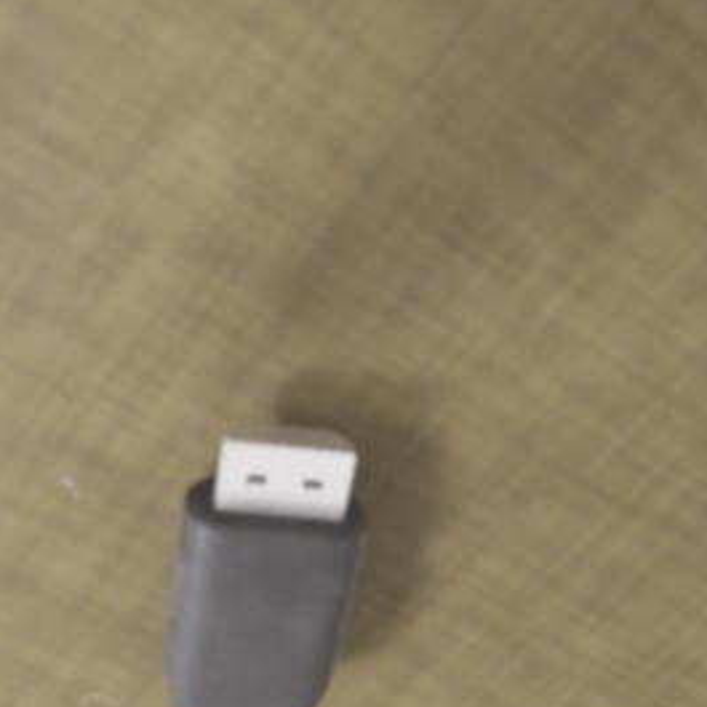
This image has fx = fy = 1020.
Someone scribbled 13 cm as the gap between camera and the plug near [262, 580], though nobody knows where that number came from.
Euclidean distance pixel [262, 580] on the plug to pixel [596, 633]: 5 cm.
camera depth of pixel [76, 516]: 12 cm.
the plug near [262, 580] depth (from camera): 11 cm.
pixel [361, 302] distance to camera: 11 cm.
